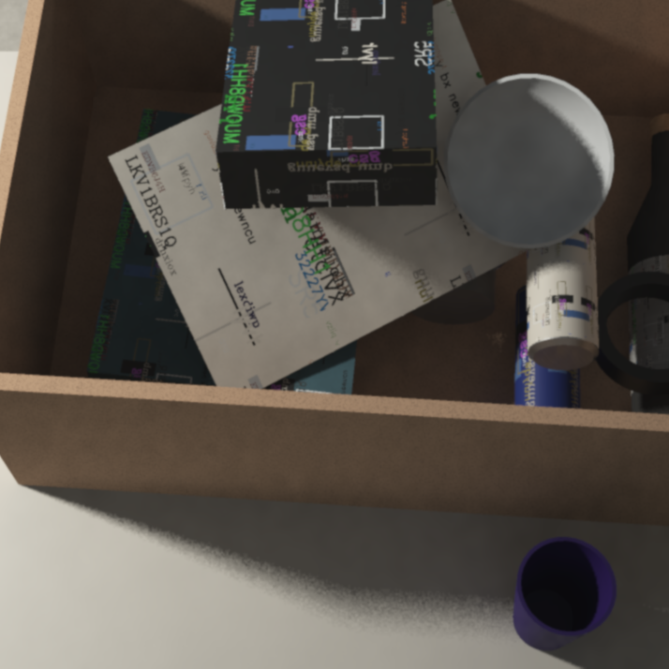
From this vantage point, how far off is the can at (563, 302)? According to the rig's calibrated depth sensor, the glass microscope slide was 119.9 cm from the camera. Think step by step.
Actual size: about 5.1 cm
Edges: (528, 294), (596, 293)
Size in pixels = sqrt((596 - 528)^2 + (294 - 293)^2) = 68 px
Focal length: about 1400 px
Depth = focal length * actual size / size in pixels = 1400 * 5.1 / 68 = 105.0 cm
